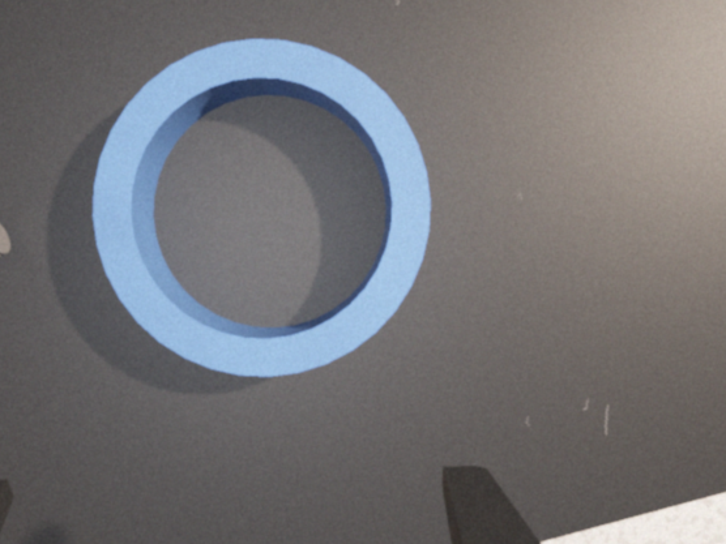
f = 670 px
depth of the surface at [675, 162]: 8.7 inches
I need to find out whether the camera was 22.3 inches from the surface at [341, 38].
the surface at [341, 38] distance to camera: 8.5 inches
